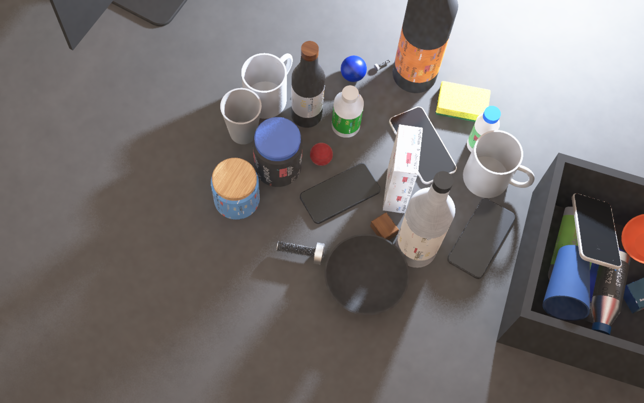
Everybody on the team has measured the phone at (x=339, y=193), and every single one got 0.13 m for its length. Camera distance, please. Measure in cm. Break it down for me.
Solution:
True size = 13.0 cm (given)
Opposite edges: (307, 209), (373, 176)
Size in the image = √((373 - 307)² + (209 - 176)²) = 74 px
Focal length ≈ 880 px
Distance from the camera = focal length × true size / size in the image = 880 × 13.0 / 74 = 154.6 cm
